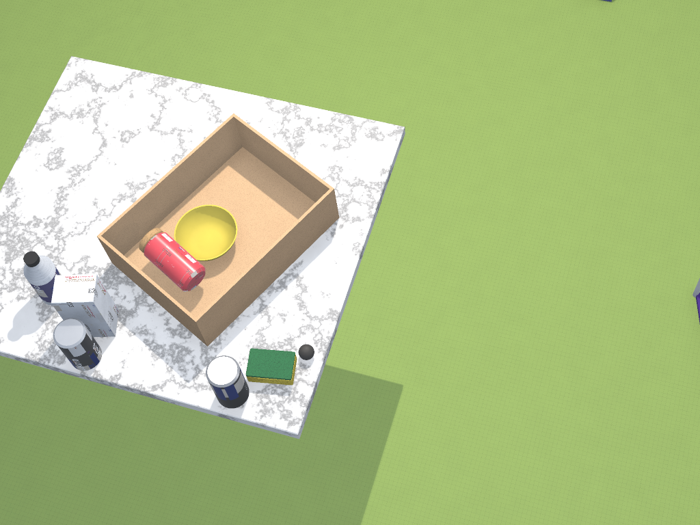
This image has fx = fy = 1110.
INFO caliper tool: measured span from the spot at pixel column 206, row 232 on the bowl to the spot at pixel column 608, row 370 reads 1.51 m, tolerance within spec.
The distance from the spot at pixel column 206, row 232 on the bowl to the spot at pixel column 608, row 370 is 1.51 m.
